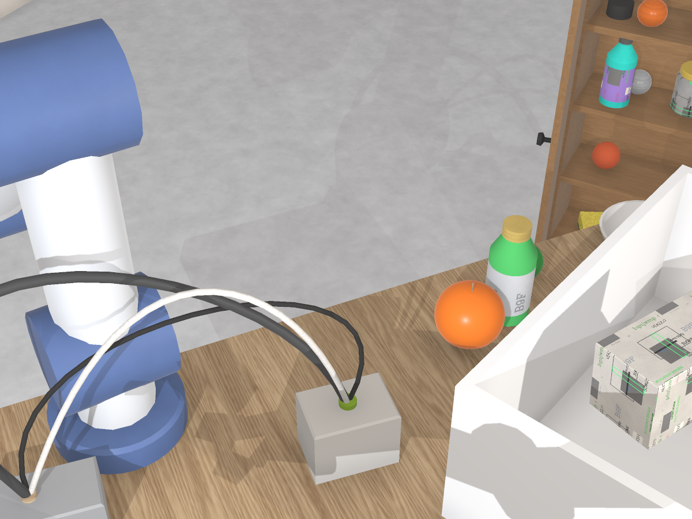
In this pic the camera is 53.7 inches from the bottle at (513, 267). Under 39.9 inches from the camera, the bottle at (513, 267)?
nope
